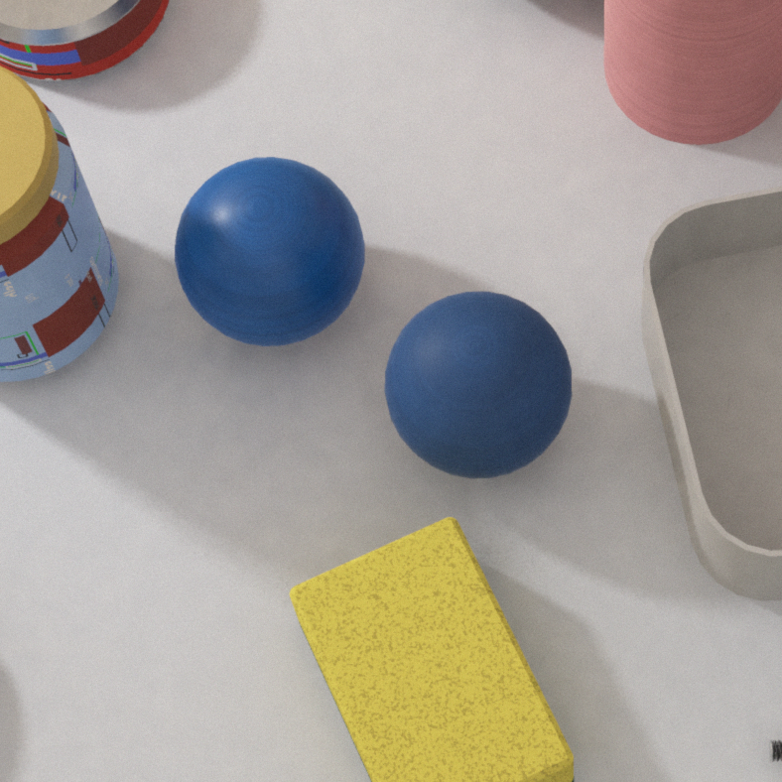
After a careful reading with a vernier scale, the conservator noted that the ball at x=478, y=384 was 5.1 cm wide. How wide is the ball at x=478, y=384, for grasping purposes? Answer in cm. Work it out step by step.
Actual size ~ 5.1 cm, as given
Answer: 5.1 cm
